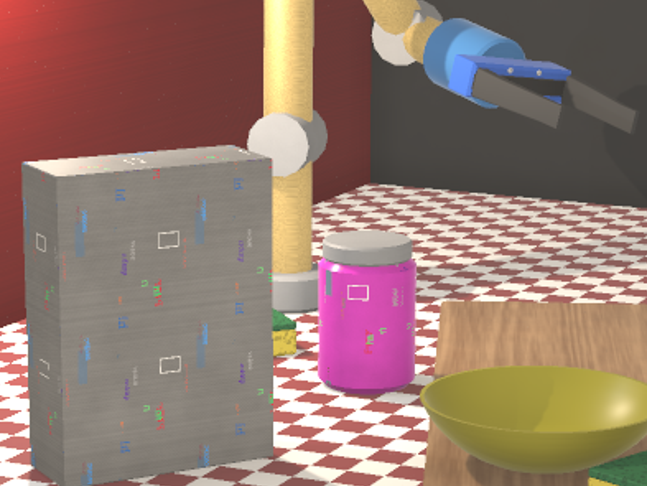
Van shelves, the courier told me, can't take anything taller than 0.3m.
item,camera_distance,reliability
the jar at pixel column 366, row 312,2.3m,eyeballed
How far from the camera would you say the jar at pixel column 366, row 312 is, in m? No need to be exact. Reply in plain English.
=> It's about 1.8m away.
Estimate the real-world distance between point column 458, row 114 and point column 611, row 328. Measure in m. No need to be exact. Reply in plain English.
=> Straight line: 0.7m.
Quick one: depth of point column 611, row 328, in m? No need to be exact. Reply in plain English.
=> Somewhere near 2m.
